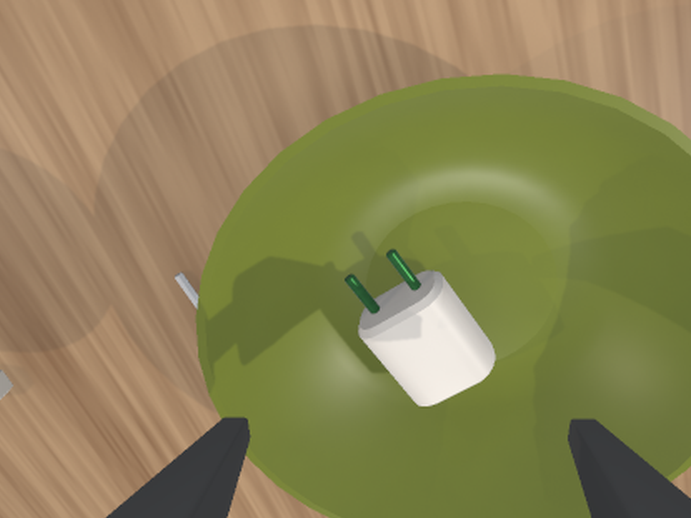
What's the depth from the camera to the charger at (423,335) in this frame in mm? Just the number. 179
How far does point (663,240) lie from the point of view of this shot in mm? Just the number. 156
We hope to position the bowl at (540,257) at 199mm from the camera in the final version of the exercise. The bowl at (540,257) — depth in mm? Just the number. 188
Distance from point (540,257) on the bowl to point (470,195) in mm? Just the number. 39
